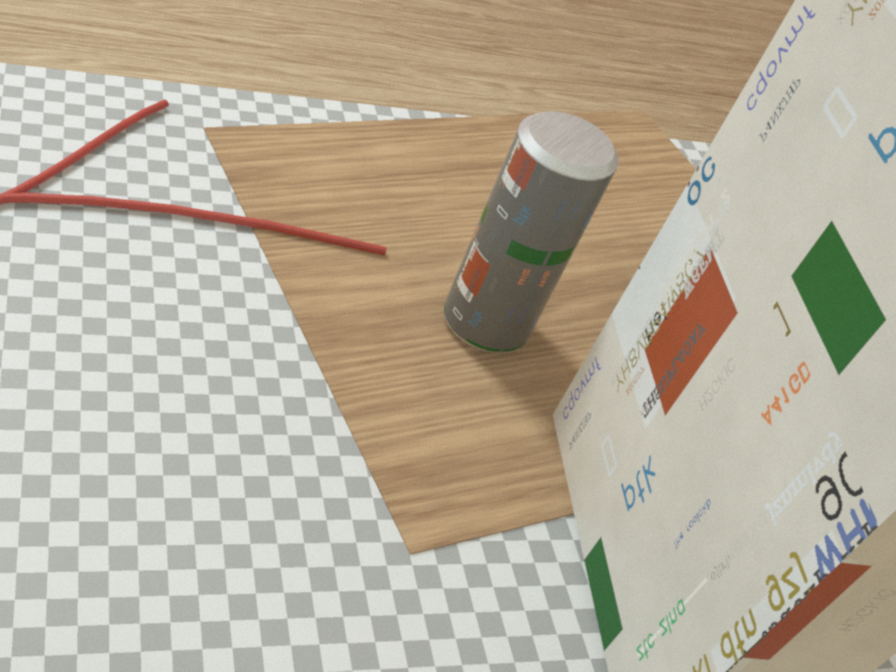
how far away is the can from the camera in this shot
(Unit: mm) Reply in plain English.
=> The range from the camera to the can is 530 mm.
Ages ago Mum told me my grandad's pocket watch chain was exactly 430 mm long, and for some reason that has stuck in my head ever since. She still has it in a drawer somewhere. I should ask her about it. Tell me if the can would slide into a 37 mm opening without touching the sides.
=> Nope.
